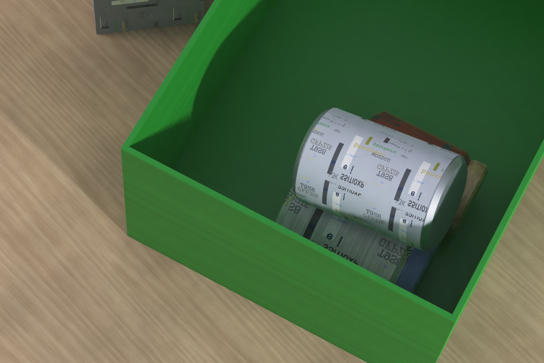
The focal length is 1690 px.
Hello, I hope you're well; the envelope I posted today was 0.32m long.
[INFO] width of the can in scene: 0.07m
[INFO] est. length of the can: 0.13m
